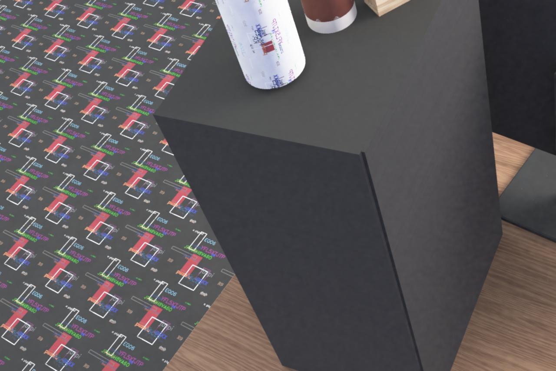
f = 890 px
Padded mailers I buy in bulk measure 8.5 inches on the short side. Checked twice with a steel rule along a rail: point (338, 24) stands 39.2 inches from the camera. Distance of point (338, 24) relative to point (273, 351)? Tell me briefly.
Straight line: 25.3 inches.
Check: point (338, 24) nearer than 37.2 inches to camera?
no
